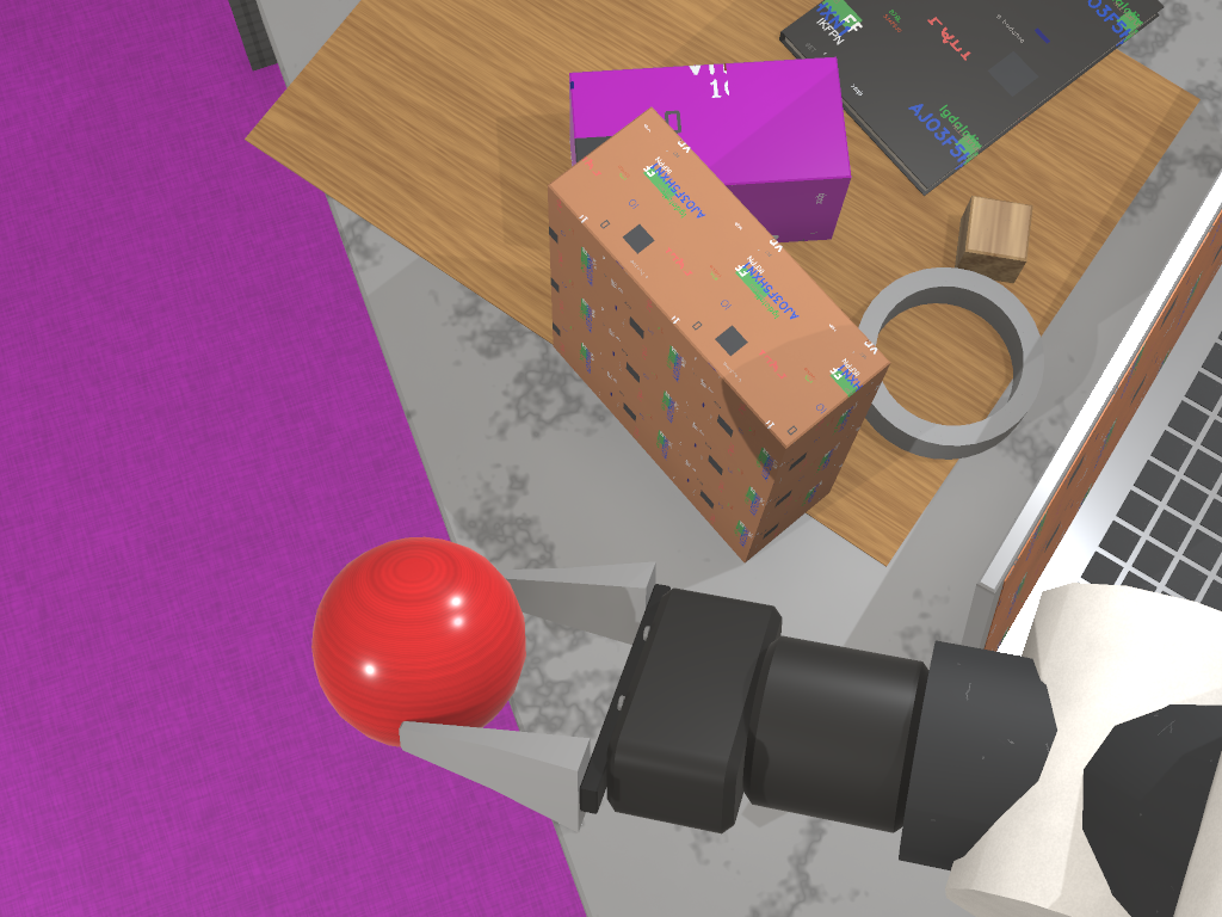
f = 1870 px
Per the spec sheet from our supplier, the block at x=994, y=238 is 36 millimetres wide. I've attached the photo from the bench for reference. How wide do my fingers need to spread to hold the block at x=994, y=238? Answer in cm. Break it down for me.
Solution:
Actual span = 3.6 cm (your figure)
So the width is 3.6 cm.
